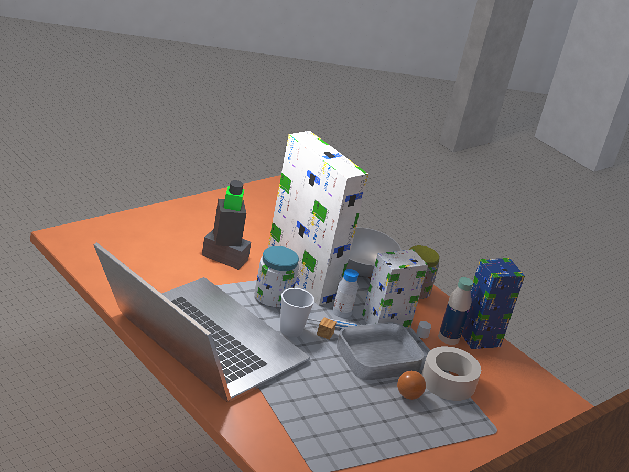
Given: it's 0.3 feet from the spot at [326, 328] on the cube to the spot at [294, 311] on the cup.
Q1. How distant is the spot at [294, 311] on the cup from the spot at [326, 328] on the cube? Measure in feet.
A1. 0.3

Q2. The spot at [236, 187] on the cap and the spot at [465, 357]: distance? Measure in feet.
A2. 2

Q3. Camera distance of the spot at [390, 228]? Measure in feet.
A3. 13.2

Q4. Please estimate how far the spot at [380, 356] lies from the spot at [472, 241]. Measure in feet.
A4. 6.4

